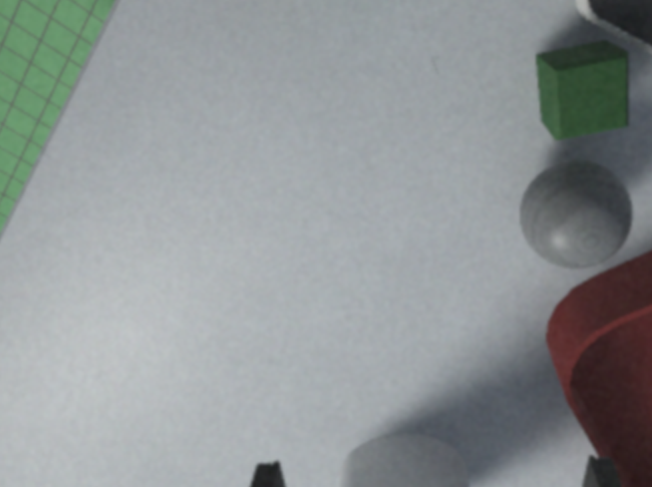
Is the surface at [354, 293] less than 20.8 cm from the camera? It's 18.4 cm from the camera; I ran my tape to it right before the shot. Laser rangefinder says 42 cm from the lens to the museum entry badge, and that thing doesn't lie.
Yes
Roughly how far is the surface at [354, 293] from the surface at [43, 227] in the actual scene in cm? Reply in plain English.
10 cm
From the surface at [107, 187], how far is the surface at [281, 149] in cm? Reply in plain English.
5.5 cm
